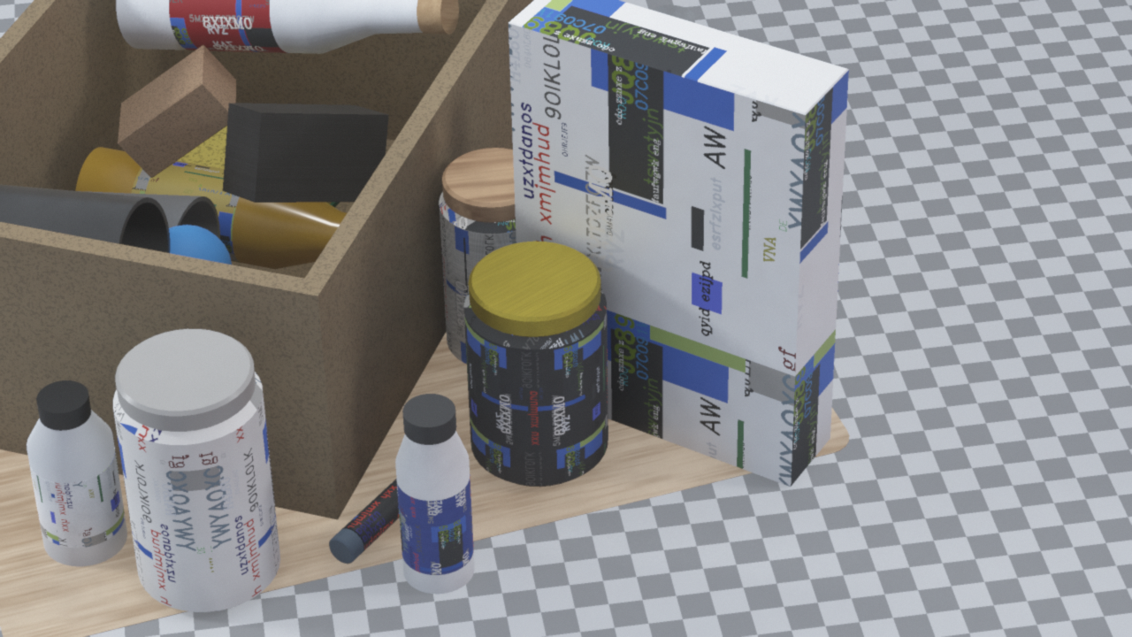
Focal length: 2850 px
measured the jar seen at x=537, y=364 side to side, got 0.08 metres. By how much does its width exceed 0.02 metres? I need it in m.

0.06 metres

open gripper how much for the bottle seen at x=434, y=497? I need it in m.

0.04 metres

